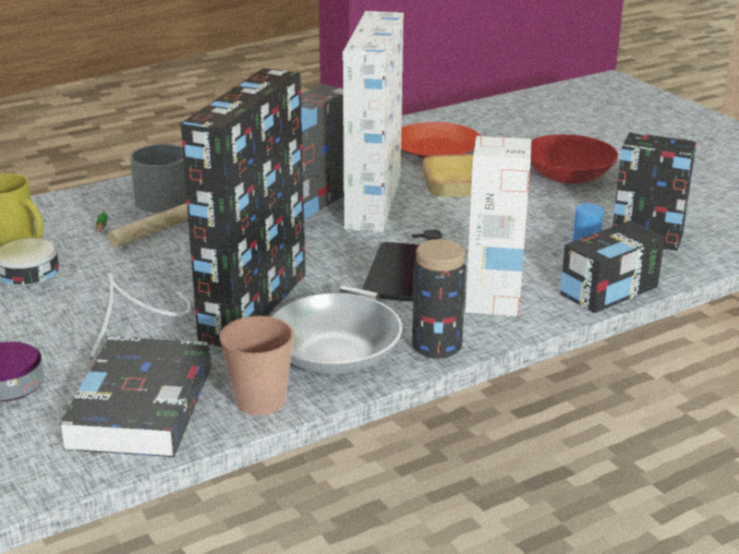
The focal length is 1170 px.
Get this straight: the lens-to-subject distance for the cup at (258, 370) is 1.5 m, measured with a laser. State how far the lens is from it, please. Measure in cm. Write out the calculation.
Distance from the camera = 150.0 cm (given)
There's nothing to calculate: the depth is 150.0 cm.
